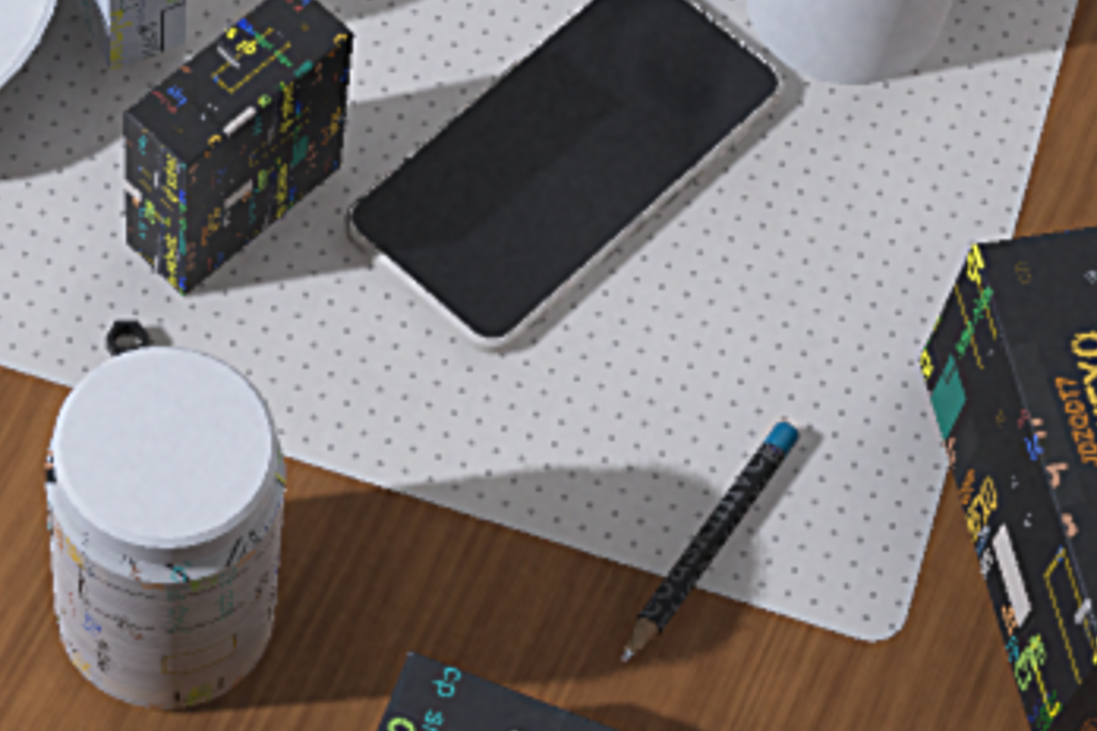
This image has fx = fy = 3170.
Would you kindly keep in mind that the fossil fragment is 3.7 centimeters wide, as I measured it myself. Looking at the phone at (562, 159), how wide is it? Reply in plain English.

In reality, the phone at (562, 159) is 7.2 centimeters wide.

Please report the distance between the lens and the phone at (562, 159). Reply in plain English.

The phone at (562, 159) is at a depth of 106.5 centimeters.

